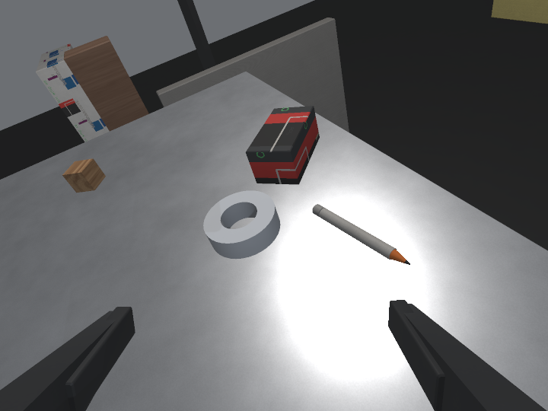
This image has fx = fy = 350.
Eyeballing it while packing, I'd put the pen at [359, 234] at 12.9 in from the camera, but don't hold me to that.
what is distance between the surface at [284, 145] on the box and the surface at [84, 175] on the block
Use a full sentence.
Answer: In the real scene, the surface at [284, 145] on the box and the surface at [84, 175] on the block are separated by 9.9 in, point to point.
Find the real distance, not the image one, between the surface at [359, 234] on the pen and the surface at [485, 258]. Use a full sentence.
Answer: Between the surface at [359, 234] on the pen and the surface at [485, 258], the distance is 3.2 in.
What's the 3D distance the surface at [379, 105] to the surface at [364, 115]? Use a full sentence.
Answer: Going straight from the surface at [379, 105] to the surface at [364, 115] covers 5.5 in.
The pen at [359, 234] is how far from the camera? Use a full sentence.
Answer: Relative to the camera, the pen at [359, 234] sits at a depth of 10.1 in.
